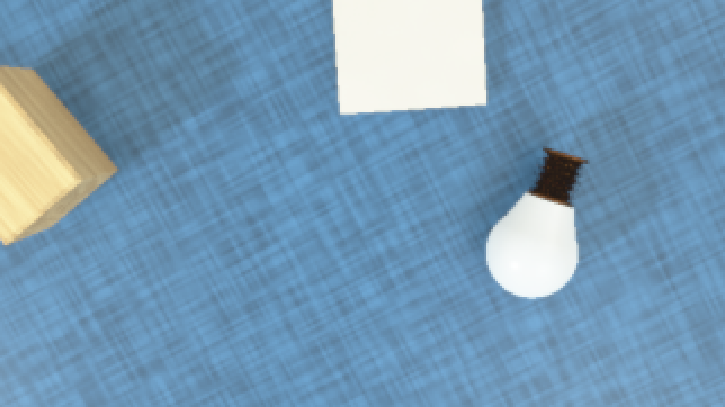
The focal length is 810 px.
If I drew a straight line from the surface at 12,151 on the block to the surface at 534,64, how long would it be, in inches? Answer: about 7.1 in
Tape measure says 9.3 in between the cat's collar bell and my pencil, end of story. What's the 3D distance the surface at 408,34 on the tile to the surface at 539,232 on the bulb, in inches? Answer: about 3.2 in
